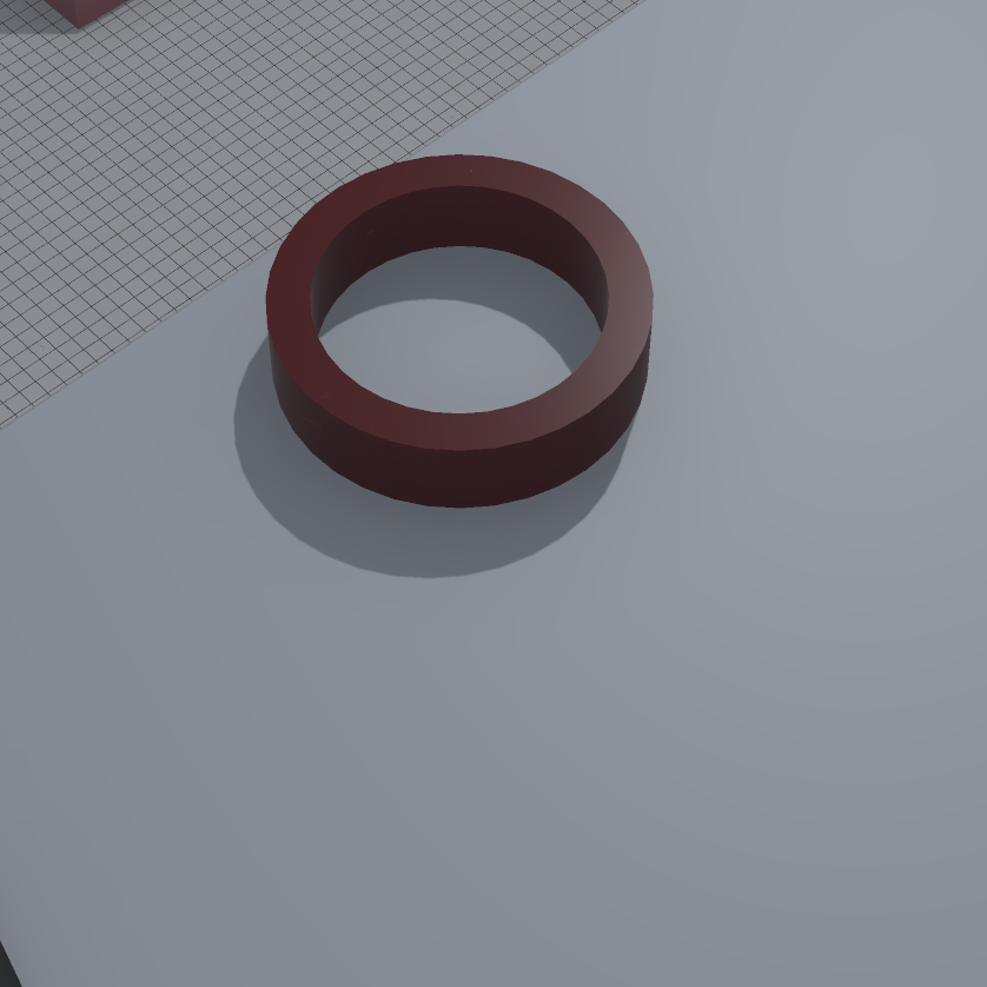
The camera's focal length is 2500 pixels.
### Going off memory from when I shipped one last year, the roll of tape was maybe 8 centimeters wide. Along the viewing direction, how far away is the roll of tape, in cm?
66.9 centimeters

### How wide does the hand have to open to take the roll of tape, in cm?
9.6 centimeters

